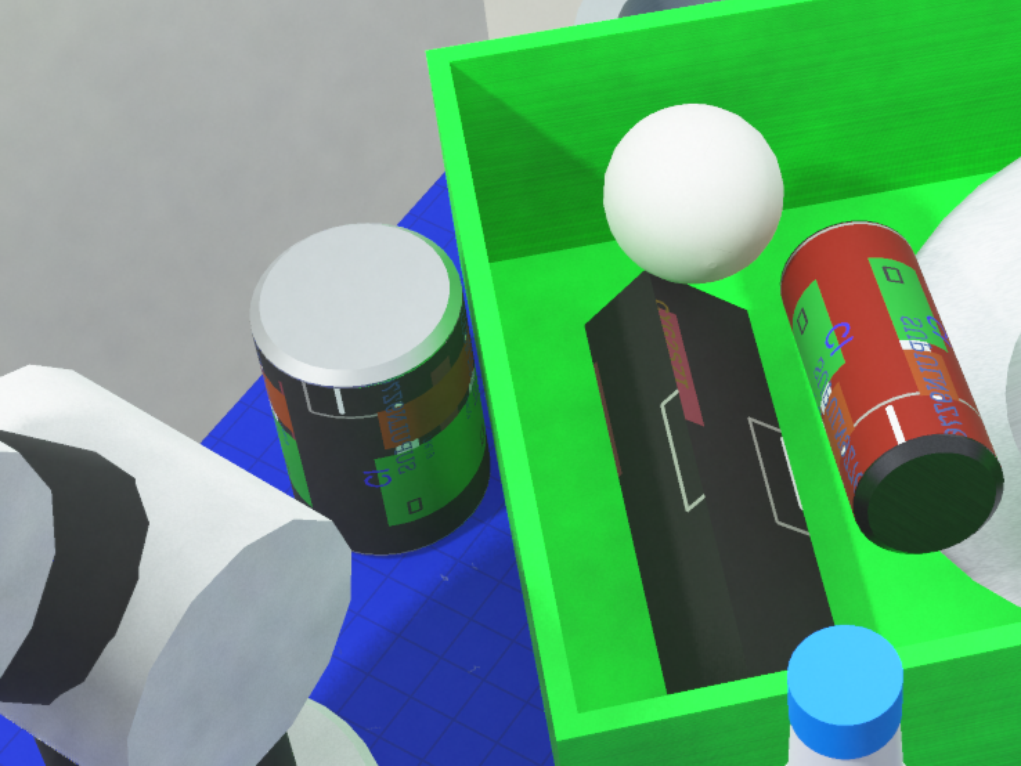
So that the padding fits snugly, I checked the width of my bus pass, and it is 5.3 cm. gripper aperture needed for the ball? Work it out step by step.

Distance from the camera ≈ 99.1 cm
Edge pixels: (603, 193), (782, 193)
Span in the image = 782 - 603 = 179 px
Focal length ≈ 2720 px
True span = distance from the camera · span in the image / focal length = 99.1 · 179 / 2720 = 6.5 cm
